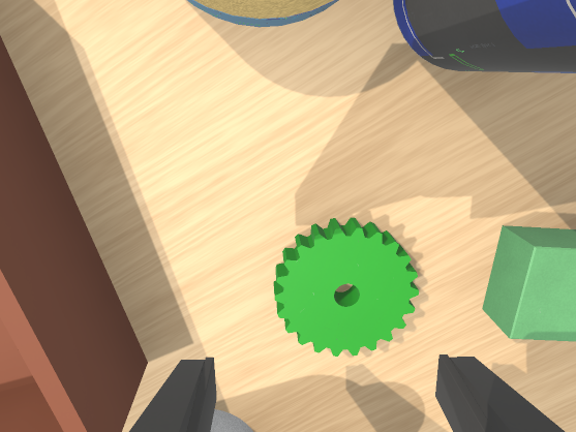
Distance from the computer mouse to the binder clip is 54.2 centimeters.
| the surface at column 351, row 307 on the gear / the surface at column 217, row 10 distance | 11.6 centimeters |
